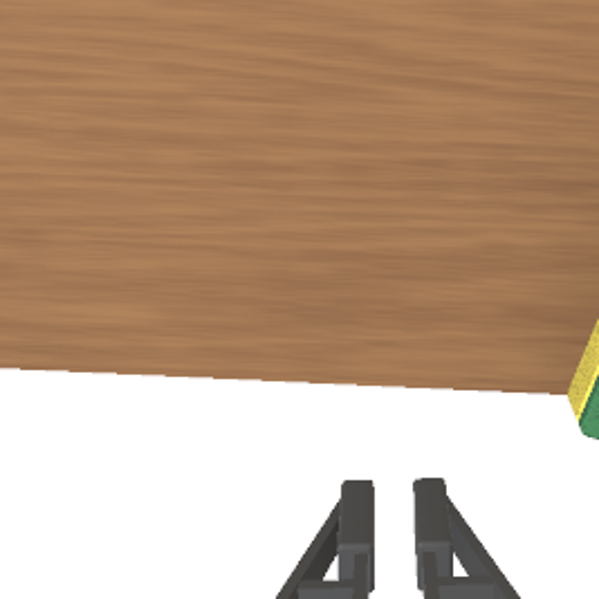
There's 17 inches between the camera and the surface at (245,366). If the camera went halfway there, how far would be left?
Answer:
8.5 inches
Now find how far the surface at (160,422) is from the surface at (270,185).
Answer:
4.7 inches
